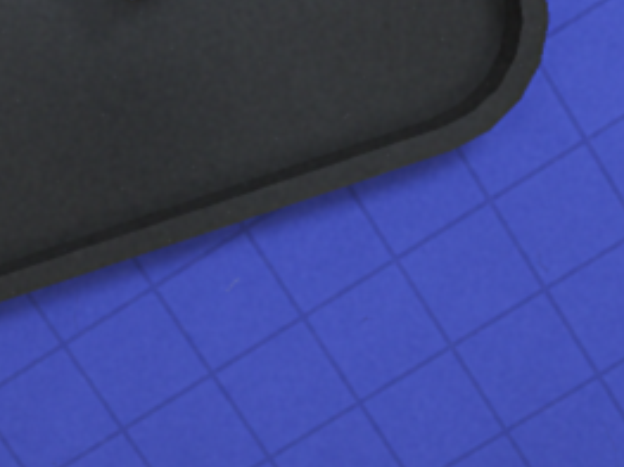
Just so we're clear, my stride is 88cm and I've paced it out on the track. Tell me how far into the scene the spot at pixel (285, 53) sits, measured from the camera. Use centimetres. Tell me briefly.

The spot at pixel (285, 53) is at a depth of 41.7 cm.

